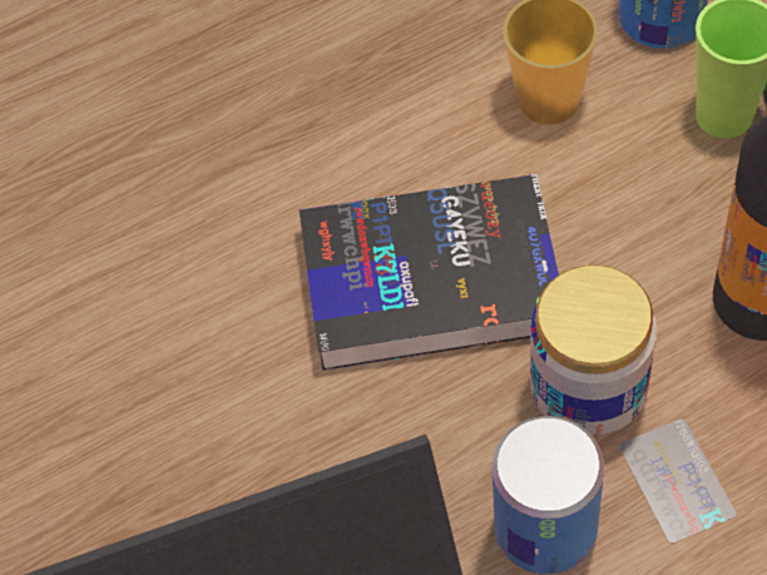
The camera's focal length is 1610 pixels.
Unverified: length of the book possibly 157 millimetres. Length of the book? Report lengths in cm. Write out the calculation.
Depth ≈ 122.4 cm
Edge pixels: (310, 290), (553, 253)
Size in the image = √((553 − 310)² + (290 − 253)²) = 246 px
Actual size = depth × size in the image / focal length = 122.4 × 246 / 1610 = 18.7 cm
